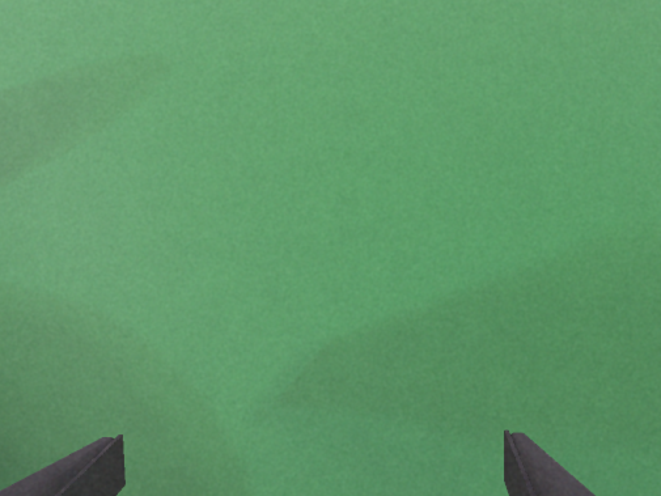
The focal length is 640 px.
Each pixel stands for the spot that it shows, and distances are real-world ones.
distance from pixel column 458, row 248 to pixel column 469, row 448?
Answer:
6.5 cm.
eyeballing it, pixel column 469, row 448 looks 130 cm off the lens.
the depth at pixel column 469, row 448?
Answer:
13.5 cm.
